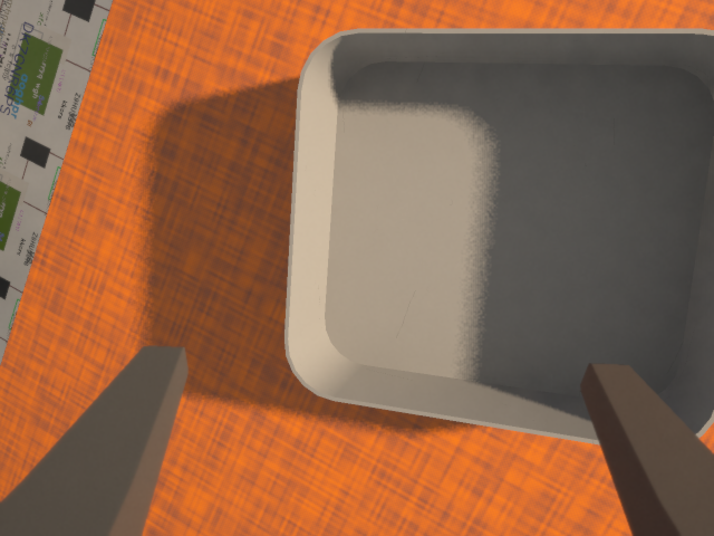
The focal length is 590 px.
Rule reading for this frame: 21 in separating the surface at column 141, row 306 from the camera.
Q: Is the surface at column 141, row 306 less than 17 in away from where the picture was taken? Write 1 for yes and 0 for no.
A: 0
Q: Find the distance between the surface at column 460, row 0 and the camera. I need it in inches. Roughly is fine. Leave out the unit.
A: 17
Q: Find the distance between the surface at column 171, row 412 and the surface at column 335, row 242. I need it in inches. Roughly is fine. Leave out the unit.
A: 14
